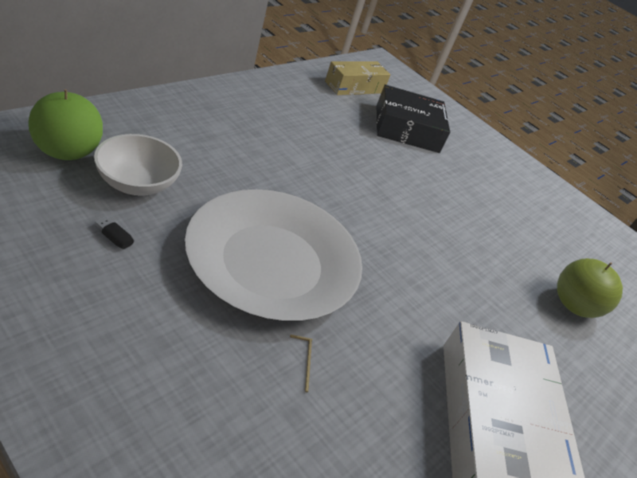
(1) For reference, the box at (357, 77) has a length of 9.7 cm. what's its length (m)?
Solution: 0.097 m.
